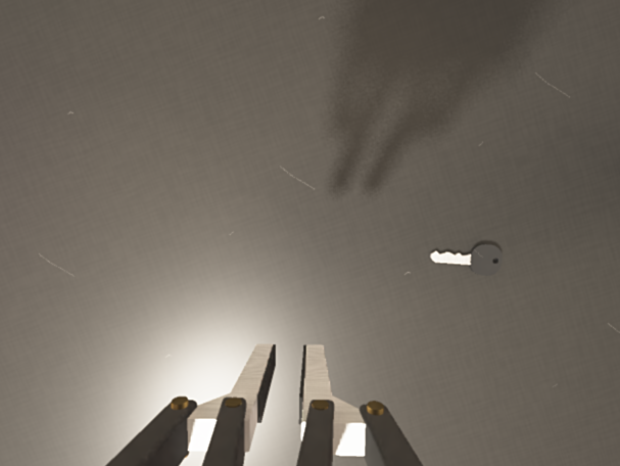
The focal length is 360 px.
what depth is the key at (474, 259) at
9.5 in

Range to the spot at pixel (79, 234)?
9.5 in

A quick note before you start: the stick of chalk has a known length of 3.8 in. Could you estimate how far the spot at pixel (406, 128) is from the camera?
9.3 in

